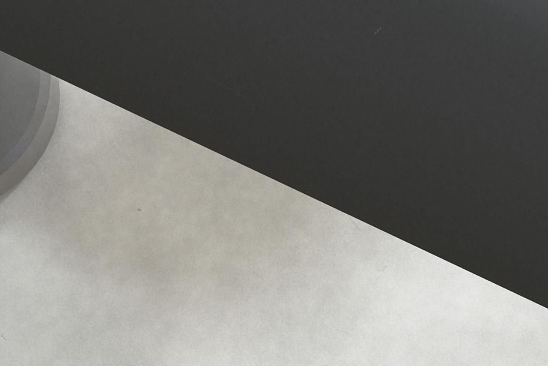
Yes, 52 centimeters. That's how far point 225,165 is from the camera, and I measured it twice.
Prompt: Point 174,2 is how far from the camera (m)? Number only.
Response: 0.194

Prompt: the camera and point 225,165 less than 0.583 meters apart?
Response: yes

